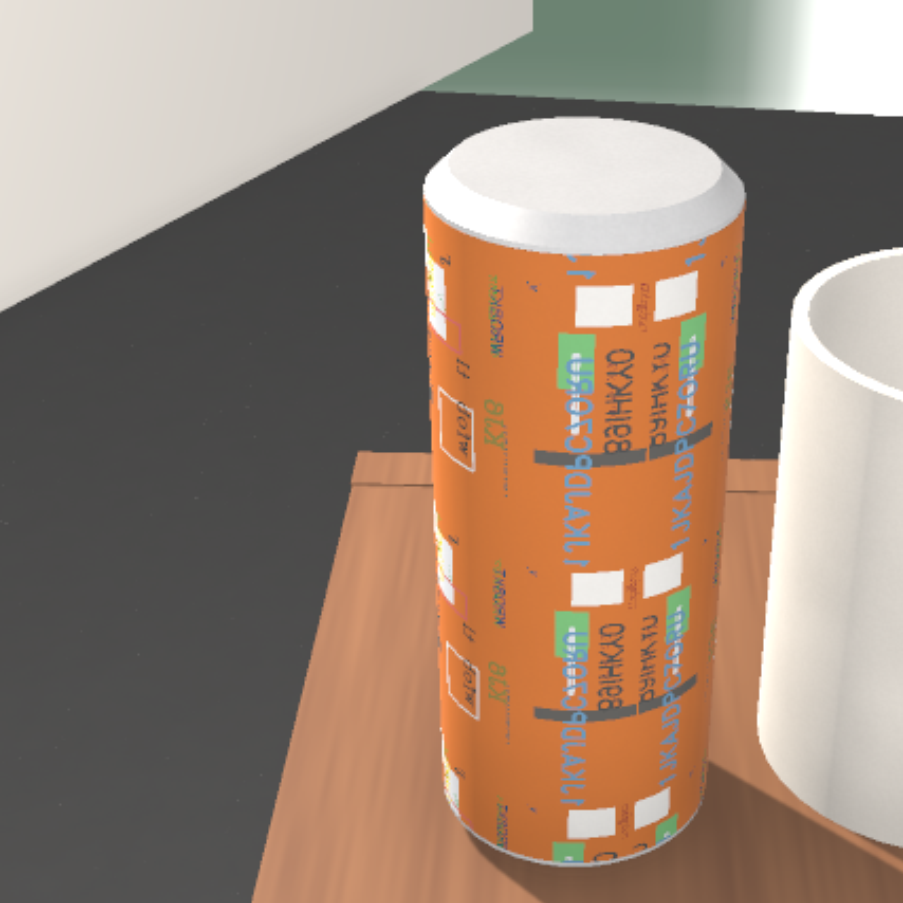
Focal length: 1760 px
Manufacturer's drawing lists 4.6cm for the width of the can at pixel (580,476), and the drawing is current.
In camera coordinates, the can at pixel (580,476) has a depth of 26.3cm.
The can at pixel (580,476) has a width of 4.6cm.
